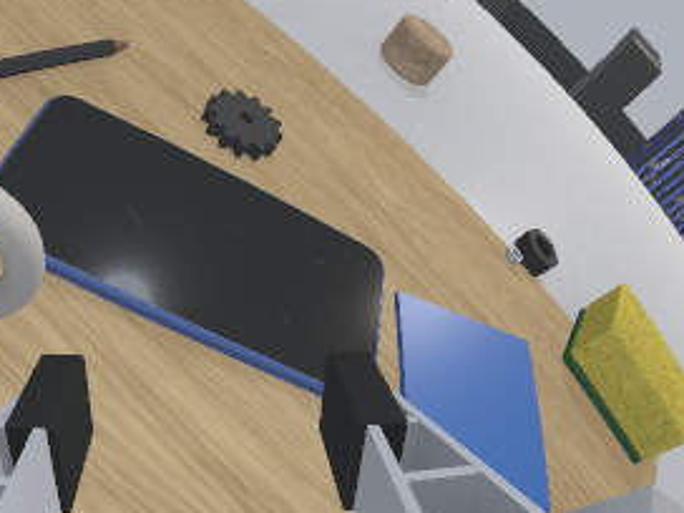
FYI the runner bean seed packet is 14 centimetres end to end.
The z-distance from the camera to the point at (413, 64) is 39 centimetres.
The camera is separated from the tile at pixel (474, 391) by 26 centimetres.
